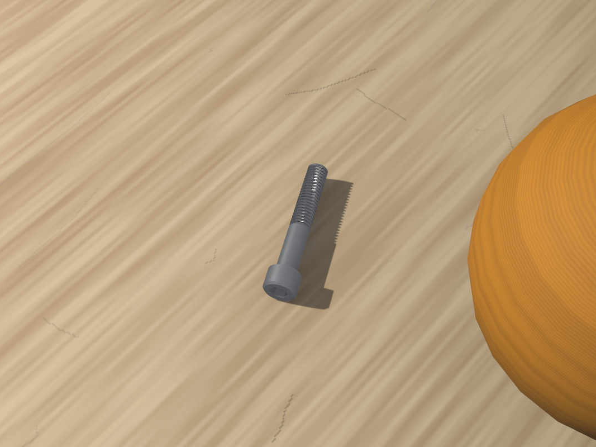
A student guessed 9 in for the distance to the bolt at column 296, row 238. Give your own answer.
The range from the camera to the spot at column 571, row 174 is 8 in.
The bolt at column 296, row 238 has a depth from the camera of 10 in.
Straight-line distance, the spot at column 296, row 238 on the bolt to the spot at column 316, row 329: 1 in.
